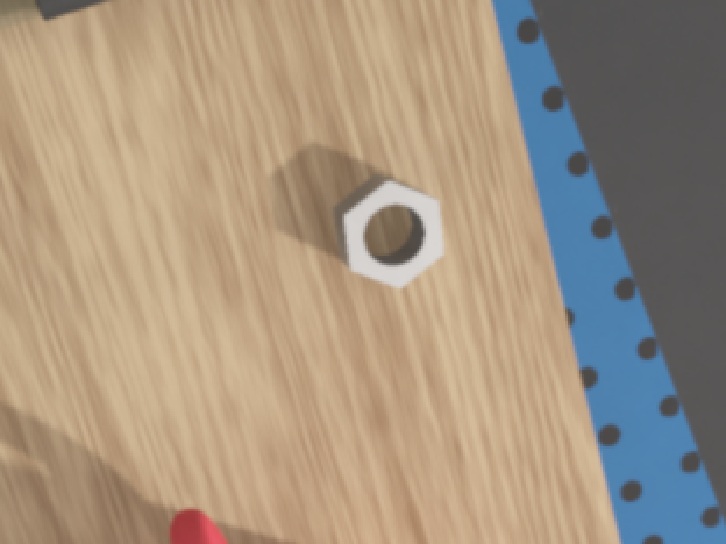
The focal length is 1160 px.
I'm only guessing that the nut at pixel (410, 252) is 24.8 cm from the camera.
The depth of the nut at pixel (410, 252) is 31.9 cm.
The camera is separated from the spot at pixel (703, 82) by 109 cm.
